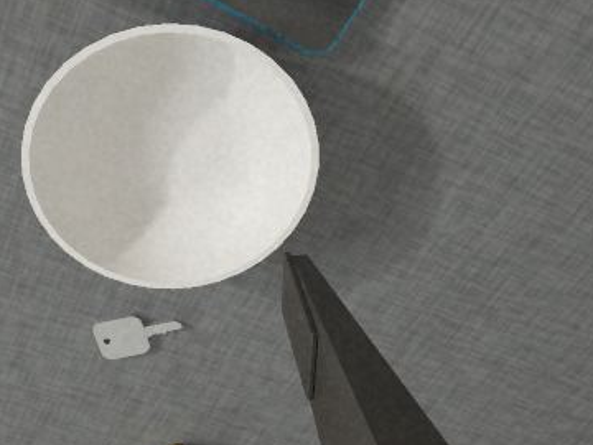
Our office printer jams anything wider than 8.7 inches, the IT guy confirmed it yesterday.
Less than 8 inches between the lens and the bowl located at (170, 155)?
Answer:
no
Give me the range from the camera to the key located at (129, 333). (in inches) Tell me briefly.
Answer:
13 inches or so.
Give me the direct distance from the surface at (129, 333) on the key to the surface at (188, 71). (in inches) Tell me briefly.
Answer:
6 inches or so.
